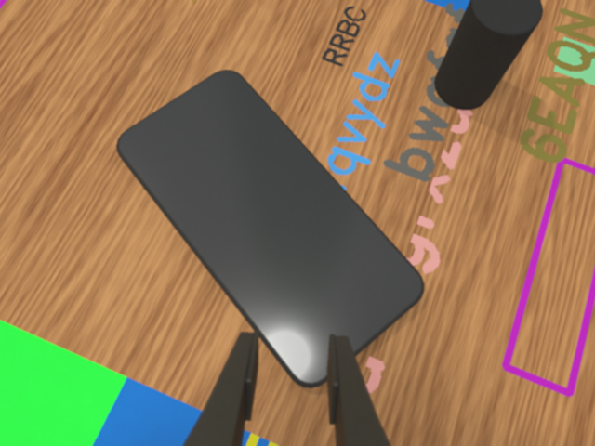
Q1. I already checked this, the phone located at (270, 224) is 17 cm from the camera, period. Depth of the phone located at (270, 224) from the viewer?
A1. 17 cm

